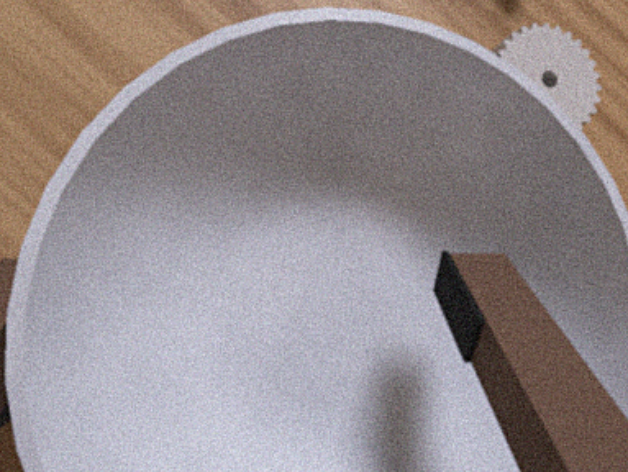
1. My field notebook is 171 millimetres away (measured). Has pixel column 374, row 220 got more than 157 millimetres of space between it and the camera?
No.
